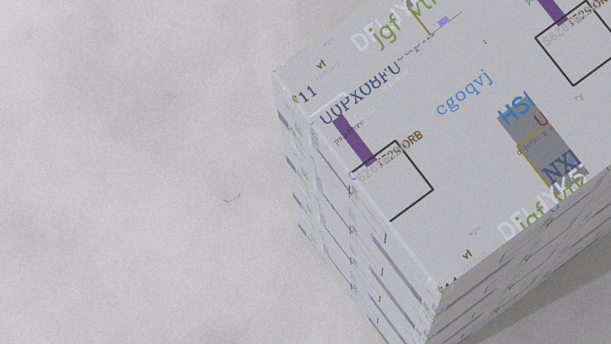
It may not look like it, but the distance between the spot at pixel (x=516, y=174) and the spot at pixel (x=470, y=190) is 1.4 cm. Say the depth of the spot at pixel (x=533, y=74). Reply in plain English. That's 54 cm.
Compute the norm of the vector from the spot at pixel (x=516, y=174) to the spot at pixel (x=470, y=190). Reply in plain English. According to the information above, 1.4 cm.
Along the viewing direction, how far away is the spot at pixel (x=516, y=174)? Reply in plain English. 53.4 cm from the camera.
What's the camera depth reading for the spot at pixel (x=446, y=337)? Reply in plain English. 70.3 cm.
